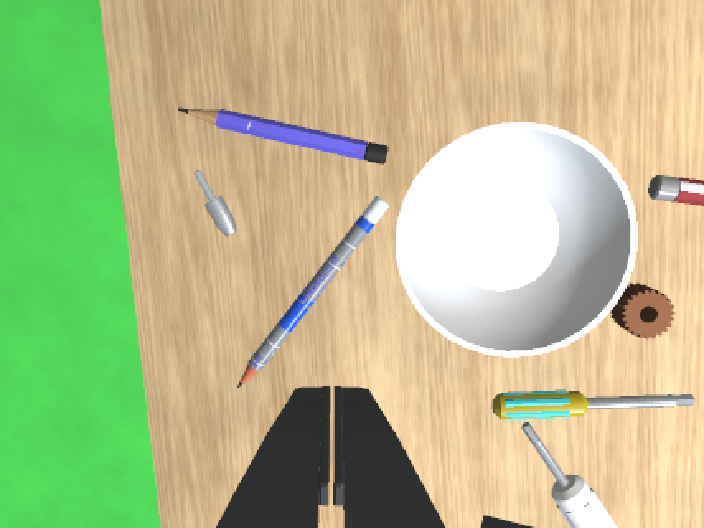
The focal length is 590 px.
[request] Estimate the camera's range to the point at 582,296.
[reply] about 297 mm
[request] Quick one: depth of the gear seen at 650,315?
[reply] about 305 mm
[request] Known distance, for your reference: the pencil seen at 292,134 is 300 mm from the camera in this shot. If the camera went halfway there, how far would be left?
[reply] 150 mm
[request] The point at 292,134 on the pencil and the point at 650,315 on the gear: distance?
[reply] about 203 mm
